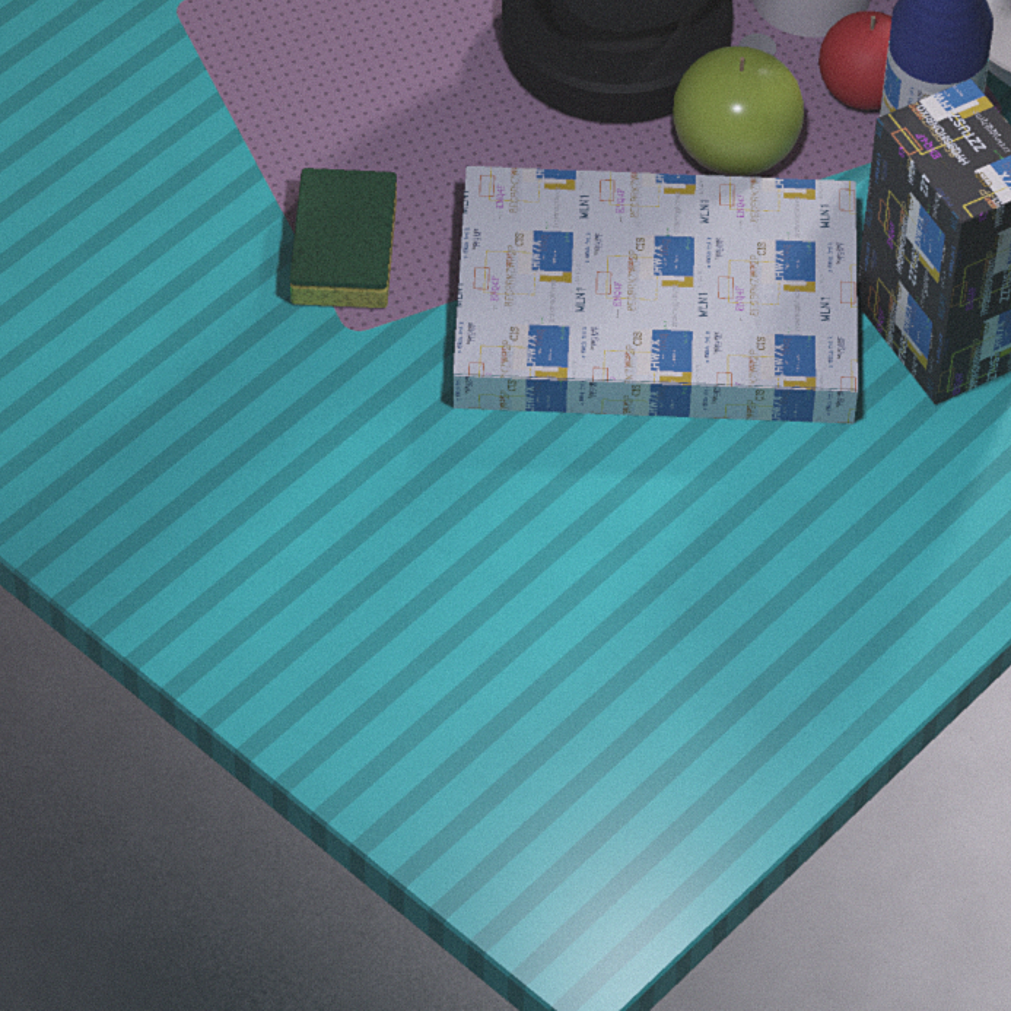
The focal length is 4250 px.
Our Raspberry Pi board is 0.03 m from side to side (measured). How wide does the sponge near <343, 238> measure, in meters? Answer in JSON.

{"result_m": 0.06}

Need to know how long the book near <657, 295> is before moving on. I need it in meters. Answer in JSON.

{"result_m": 0.23}

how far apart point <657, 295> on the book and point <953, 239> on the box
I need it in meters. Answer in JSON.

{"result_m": 0.2}

